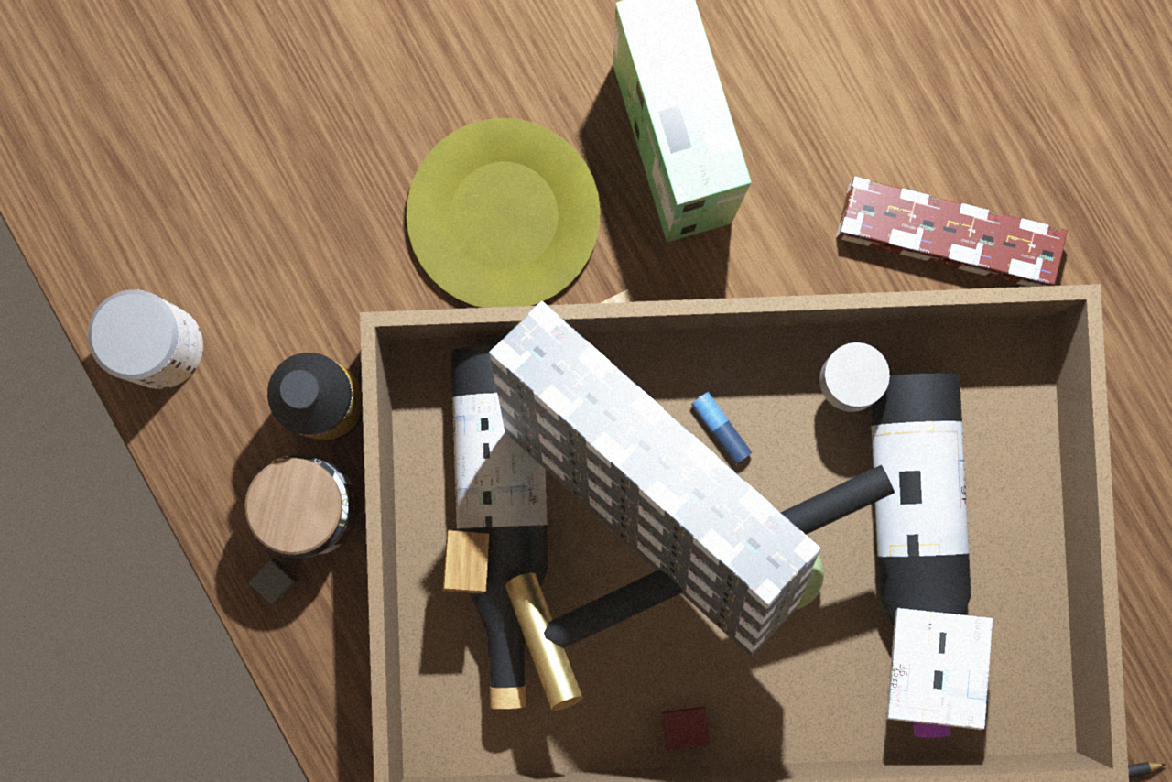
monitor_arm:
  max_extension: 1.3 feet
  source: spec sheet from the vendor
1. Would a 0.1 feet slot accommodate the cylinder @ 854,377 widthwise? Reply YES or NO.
NO
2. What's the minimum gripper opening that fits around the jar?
0.3 feet
